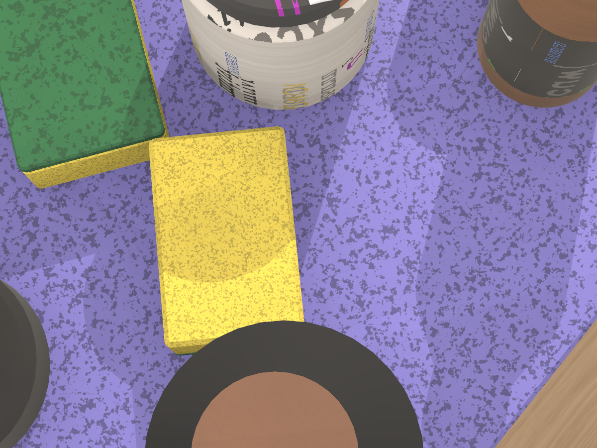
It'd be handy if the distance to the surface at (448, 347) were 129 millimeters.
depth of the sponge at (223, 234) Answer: Around 494 millimeters.
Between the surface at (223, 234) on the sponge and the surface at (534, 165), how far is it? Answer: Around 144 millimeters.
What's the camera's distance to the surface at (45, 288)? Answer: Around 528 millimeters.
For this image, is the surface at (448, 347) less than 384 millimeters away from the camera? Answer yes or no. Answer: No.
